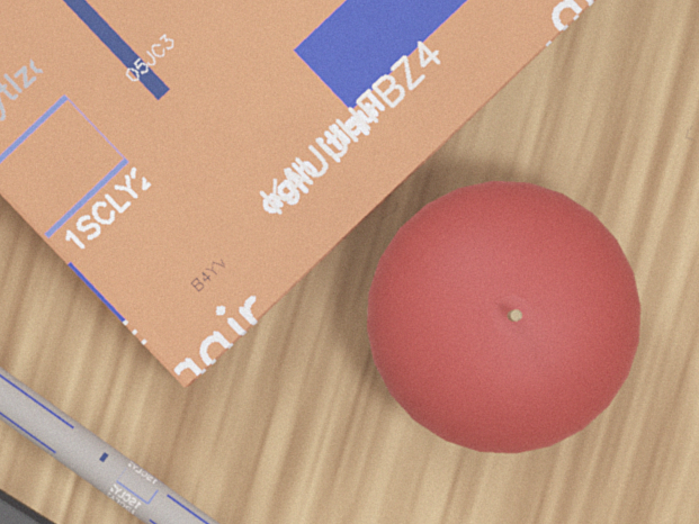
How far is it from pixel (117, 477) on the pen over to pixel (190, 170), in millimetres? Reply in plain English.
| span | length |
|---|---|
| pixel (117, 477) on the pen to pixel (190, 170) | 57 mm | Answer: 57 mm, going by the figure you gave.
